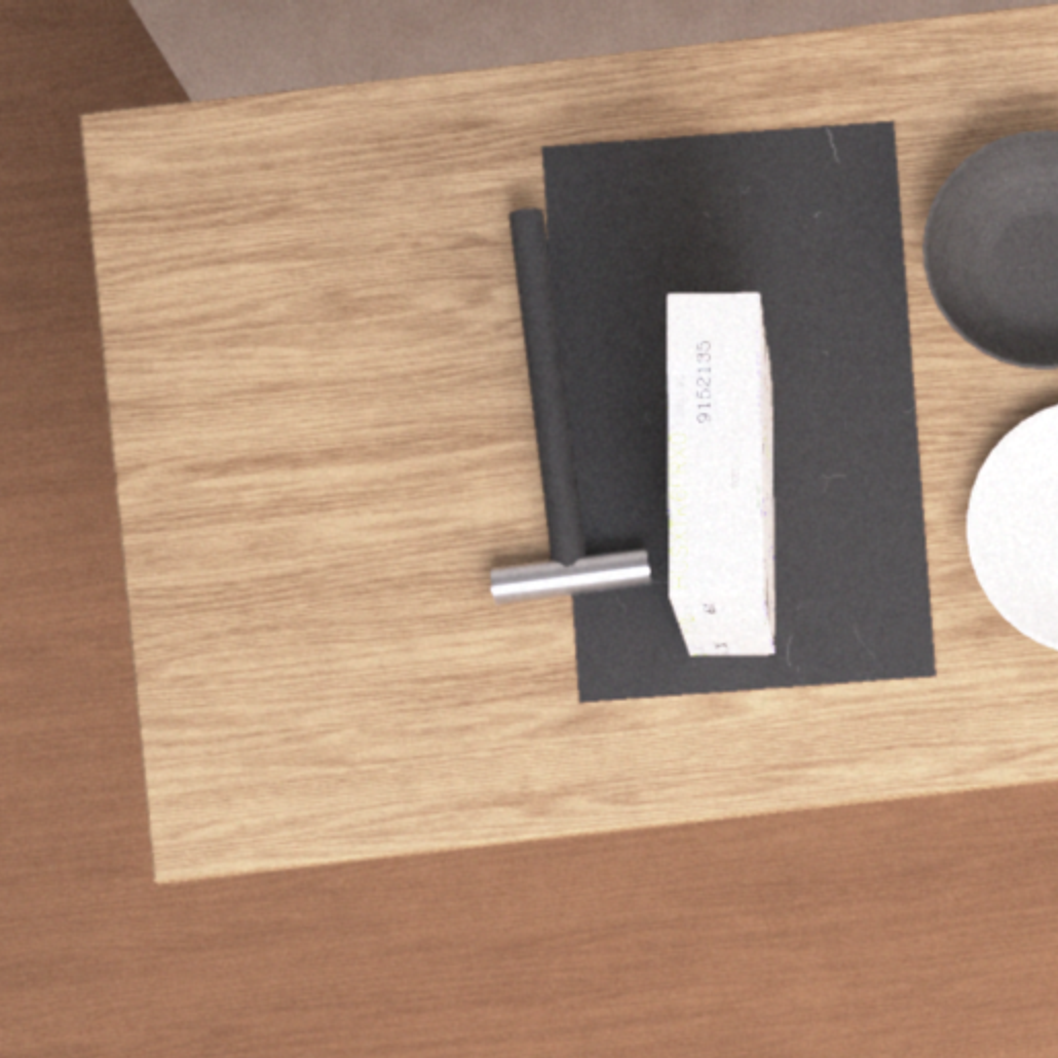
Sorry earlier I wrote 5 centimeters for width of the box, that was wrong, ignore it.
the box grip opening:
6 centimeters
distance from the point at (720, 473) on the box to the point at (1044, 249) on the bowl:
42 centimeters
